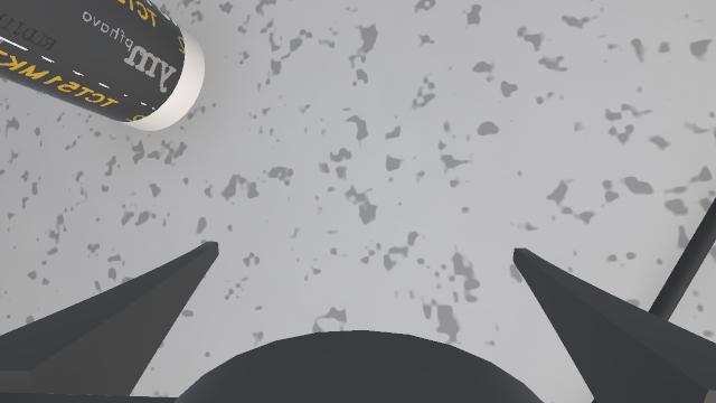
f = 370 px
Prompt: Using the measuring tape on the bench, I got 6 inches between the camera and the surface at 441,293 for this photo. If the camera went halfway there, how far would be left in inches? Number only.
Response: 3

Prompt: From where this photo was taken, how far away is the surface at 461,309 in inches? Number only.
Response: 5.9

